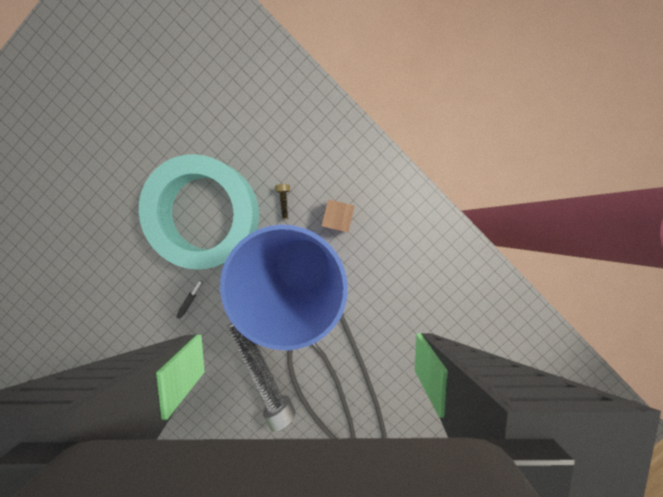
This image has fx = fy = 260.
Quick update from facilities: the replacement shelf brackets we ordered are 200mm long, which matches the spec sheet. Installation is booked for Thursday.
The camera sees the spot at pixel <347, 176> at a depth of 269mm.
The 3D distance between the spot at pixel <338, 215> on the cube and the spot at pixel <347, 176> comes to 51mm.
